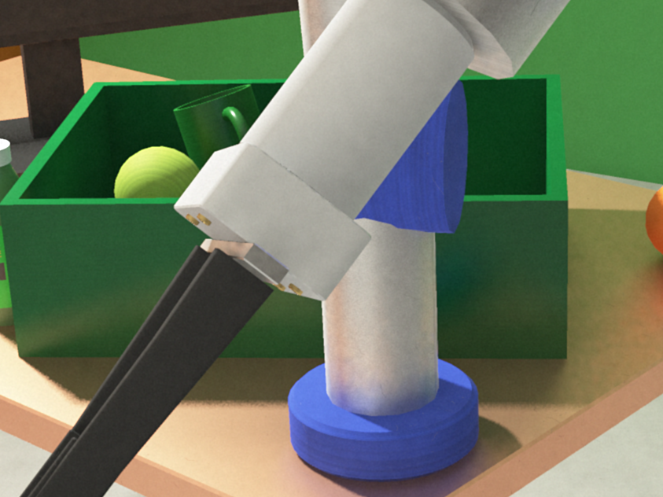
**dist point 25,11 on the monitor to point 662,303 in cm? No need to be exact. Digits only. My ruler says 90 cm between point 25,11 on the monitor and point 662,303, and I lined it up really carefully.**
90

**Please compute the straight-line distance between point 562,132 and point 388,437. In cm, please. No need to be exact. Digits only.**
46

